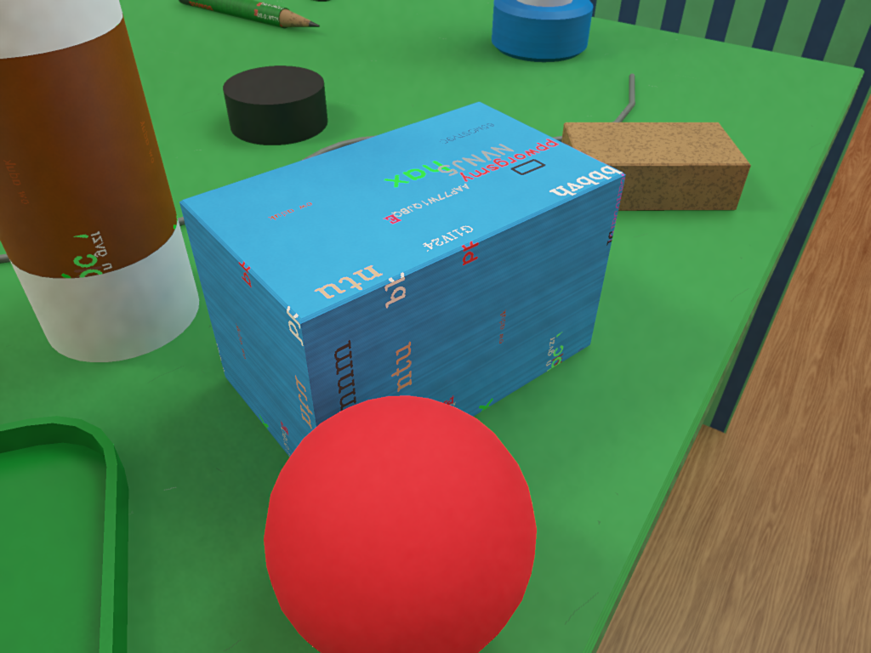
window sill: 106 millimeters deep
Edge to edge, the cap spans 56 millimeters.
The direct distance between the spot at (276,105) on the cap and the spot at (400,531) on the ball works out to 308 millimeters.
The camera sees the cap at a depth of 390 millimeters.
